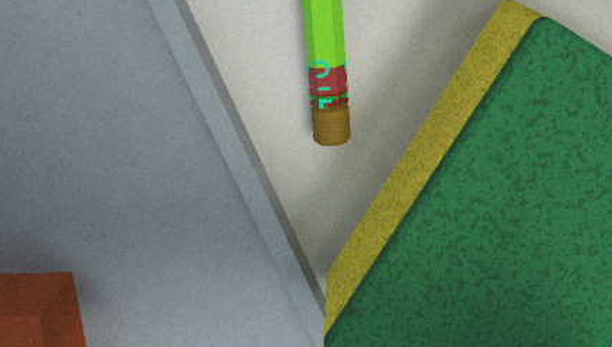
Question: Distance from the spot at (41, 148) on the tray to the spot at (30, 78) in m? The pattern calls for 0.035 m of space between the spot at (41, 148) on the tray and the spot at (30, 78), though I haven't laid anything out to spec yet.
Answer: 0.018 m

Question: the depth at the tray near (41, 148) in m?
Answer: 0.189 m

